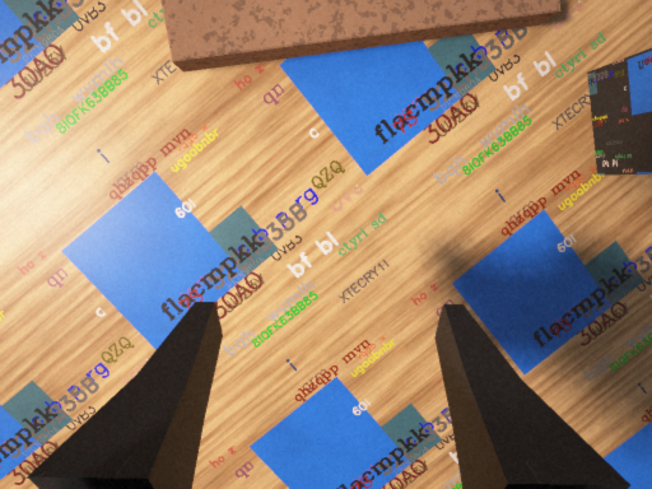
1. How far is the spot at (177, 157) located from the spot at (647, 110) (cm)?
Around 26.6 cm.
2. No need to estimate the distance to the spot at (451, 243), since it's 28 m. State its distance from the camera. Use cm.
28 m can't be right. It looks like about 28 cm.
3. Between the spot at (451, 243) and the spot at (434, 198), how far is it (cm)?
Around 3.2 cm.
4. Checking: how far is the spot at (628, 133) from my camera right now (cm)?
Around 24.6 cm.
